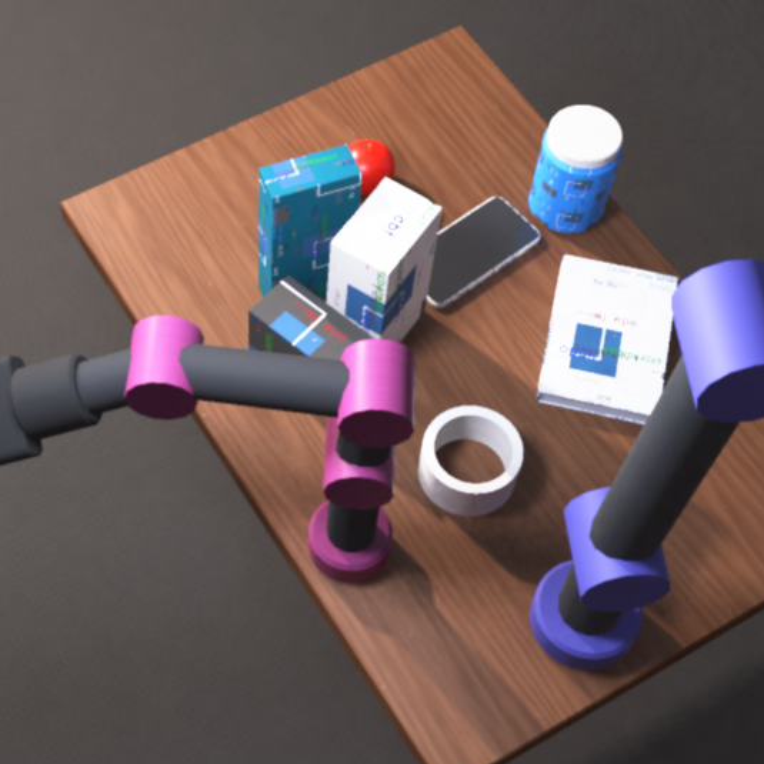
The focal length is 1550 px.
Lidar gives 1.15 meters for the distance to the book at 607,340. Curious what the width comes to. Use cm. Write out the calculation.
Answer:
Distance = 115.0 cm (your figure)
Endpoints: (550, 329), (665, 351)
Apparent span = sqrt((665 - 550)^2 + (351 - 329)^2) = 117 px
True span = distance * apparent span / focal length = 115.0 * 117 / 1550 = 8.7 cm
